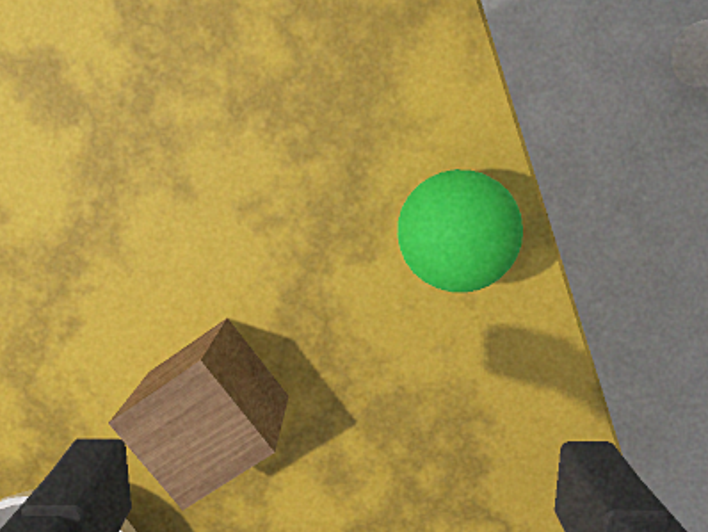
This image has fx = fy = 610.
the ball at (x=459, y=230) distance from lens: 19 centimeters
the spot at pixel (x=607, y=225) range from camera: 94 centimeters
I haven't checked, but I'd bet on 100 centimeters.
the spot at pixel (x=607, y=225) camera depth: 94 centimeters
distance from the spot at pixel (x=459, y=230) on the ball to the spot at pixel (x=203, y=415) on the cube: 11 centimeters
